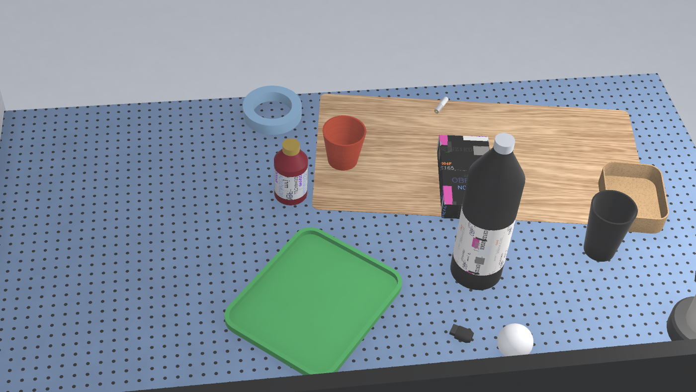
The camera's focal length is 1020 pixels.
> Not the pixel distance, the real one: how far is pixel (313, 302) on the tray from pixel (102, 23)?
2.06 meters
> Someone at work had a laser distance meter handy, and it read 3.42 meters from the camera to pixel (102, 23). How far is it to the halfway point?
1.71 meters
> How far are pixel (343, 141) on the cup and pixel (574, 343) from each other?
0.57 meters
